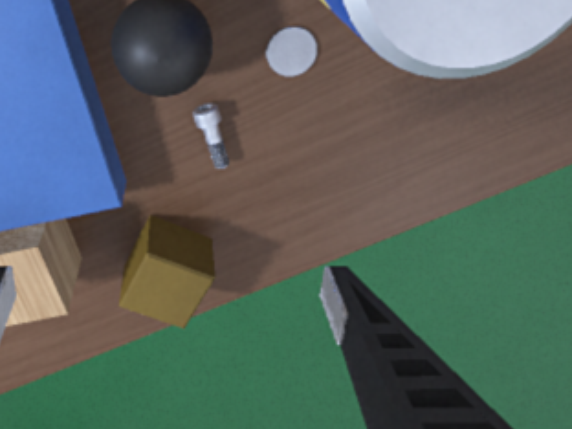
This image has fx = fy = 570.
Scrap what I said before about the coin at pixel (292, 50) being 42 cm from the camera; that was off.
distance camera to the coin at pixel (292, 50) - 26.3 cm
